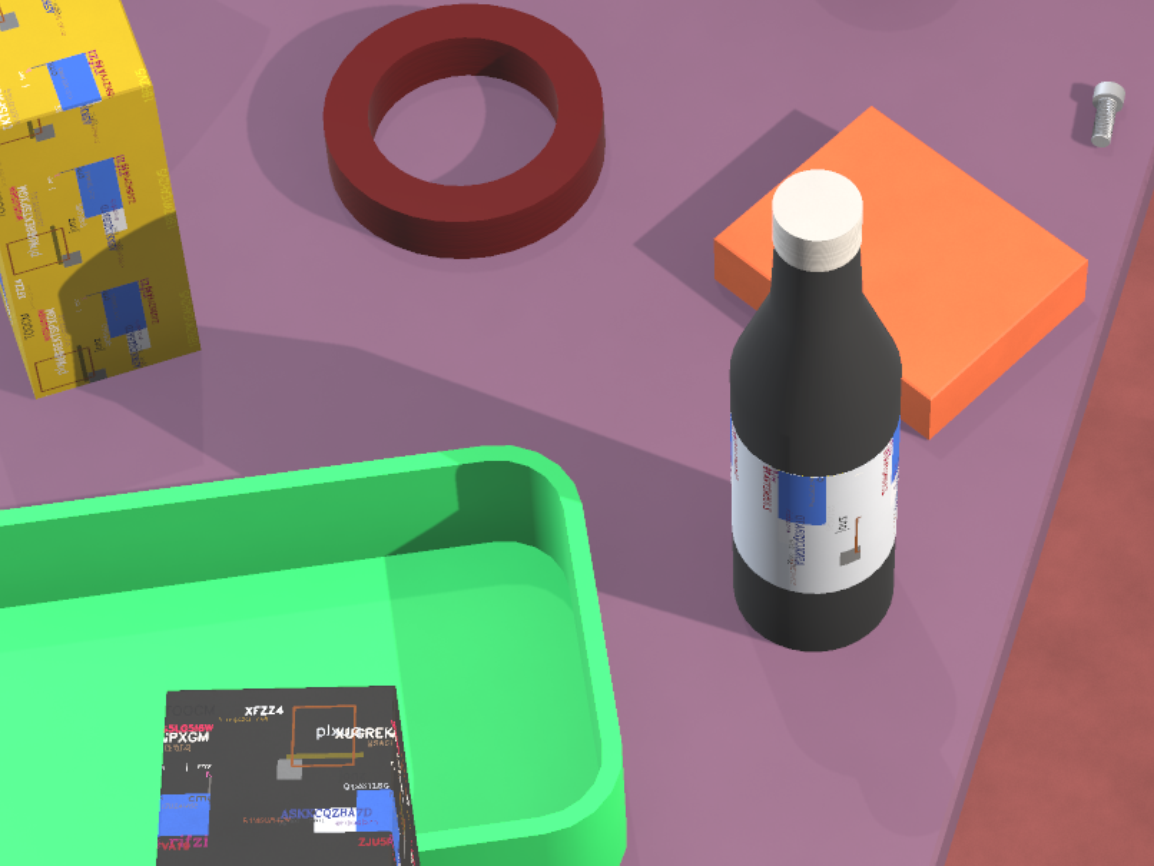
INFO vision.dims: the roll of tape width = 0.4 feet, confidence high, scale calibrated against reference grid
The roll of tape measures 0.4 feet across.
